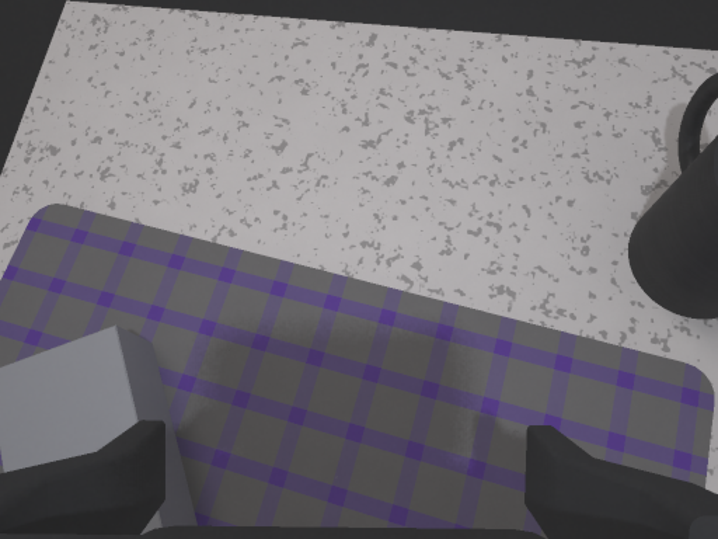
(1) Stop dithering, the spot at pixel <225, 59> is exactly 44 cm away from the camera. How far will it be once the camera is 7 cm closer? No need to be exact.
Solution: That would be 37 cm.
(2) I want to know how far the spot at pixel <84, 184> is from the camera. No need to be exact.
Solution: It's 42 cm away.
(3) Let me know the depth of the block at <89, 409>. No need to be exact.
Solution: The depth is 31 cm.
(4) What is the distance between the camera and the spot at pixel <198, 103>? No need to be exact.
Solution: 43 cm from the camera.
